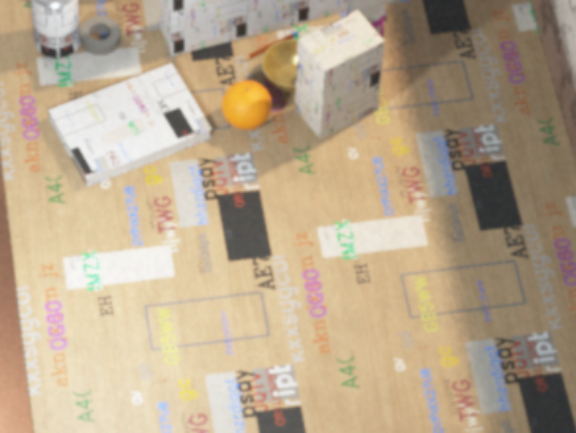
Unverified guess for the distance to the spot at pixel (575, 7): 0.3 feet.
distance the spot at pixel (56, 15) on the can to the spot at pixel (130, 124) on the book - 0.6 feet.
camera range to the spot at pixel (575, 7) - 11.8 feet.
